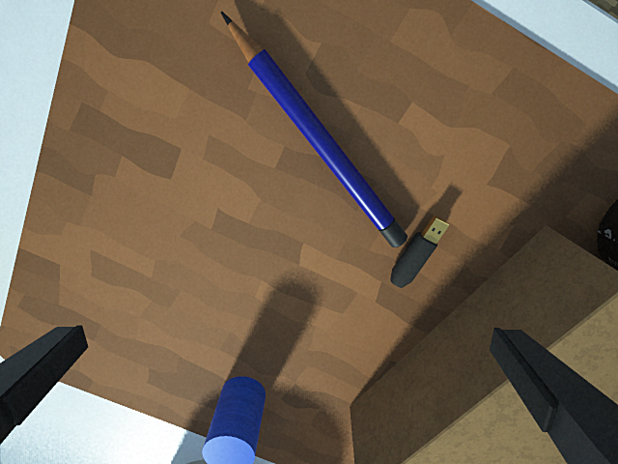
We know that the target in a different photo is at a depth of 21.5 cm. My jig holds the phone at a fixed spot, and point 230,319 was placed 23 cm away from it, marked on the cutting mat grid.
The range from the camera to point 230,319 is 23 cm.
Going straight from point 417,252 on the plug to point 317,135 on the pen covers 8.1 cm.
